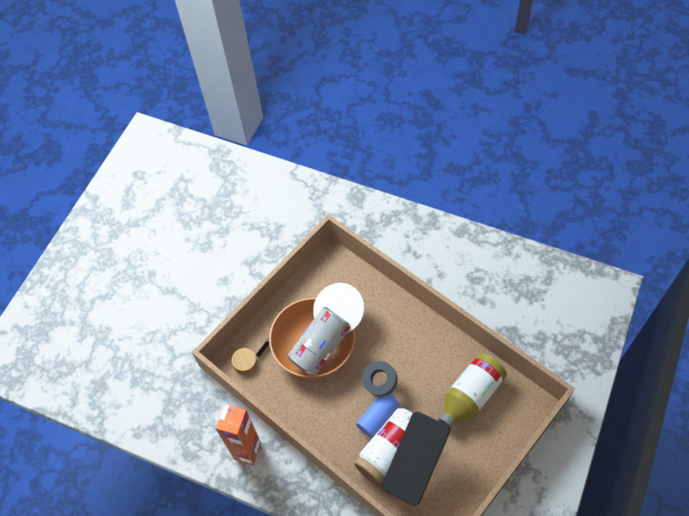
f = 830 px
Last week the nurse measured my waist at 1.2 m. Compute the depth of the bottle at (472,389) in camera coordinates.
~1.53 m
